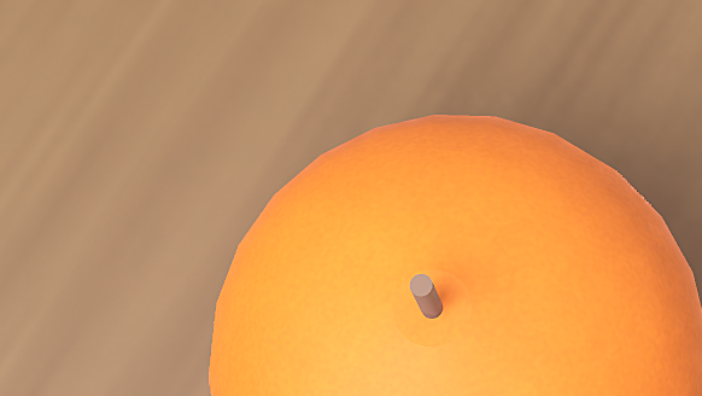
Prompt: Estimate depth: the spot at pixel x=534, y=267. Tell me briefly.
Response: 23.6 cm, roughly.

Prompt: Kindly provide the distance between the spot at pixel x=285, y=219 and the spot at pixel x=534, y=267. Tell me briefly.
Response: Roughly 3.2 cm.

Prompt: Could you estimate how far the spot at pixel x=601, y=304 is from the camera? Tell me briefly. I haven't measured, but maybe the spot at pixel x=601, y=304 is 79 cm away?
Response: 23.7 cm, roughly.

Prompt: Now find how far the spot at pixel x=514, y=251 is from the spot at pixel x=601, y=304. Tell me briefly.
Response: Roughly 1.2 cm in a straight line.

